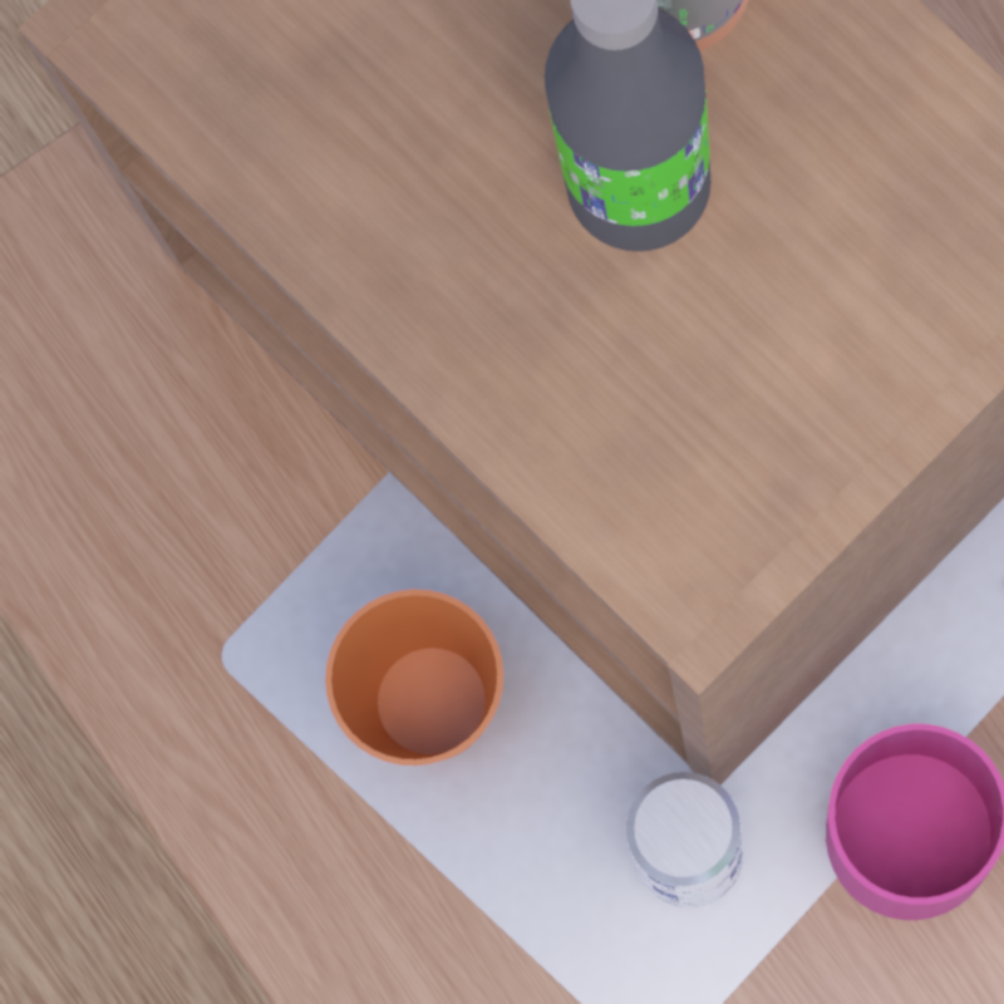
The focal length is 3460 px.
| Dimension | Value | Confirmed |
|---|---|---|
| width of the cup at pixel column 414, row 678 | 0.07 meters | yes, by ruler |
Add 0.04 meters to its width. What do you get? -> 0.11 meters.
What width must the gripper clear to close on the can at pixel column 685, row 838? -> About 0.04 meters.
